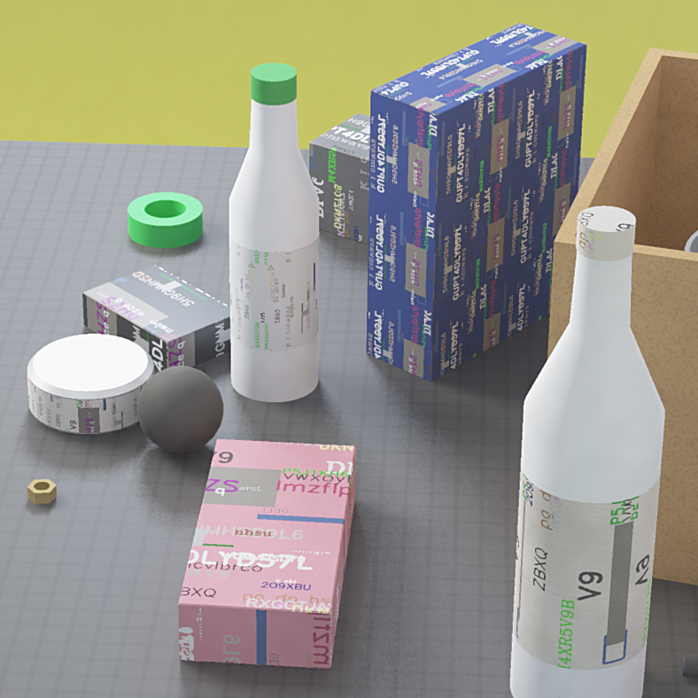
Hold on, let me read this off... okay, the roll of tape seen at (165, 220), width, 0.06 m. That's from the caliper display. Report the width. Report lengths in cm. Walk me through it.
Real span ~ 6.0 cm (your figure)
No estimate is needed, so the answer is 6.0 cm.
